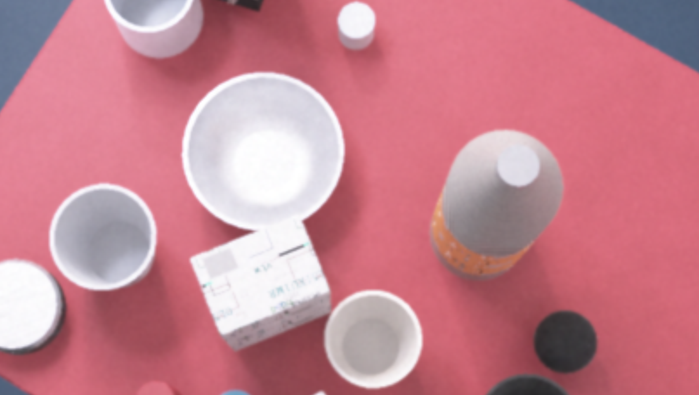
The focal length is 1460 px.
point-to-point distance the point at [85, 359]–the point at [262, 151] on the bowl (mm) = 252
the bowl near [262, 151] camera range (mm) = 1363
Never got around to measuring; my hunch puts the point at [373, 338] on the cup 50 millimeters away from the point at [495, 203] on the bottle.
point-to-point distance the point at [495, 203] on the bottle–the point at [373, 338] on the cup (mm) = 290
